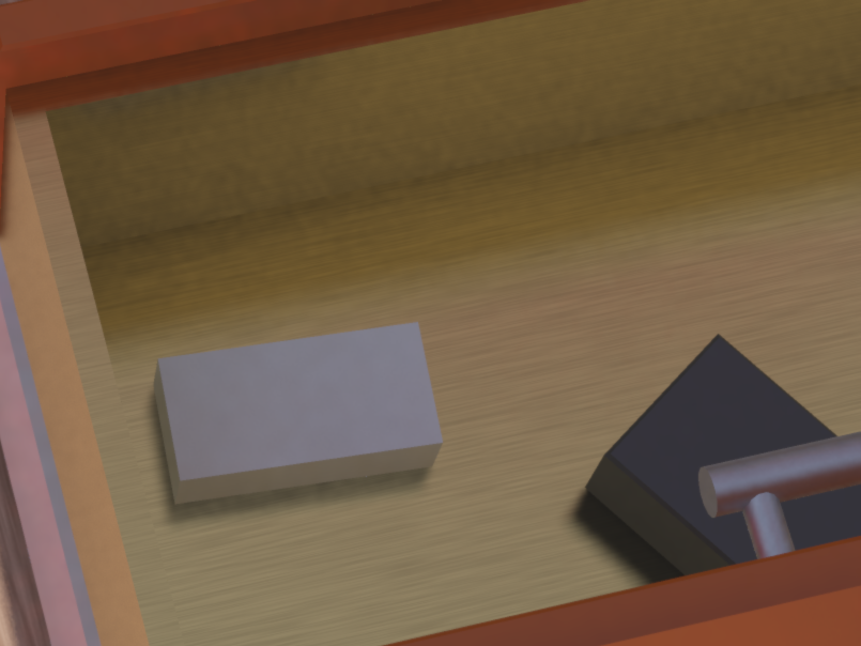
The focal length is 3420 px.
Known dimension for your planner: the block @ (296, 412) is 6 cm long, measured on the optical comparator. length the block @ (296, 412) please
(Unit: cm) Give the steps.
Physical size: about 6.0 cm (your figure)
So the length is 6.0 cm.
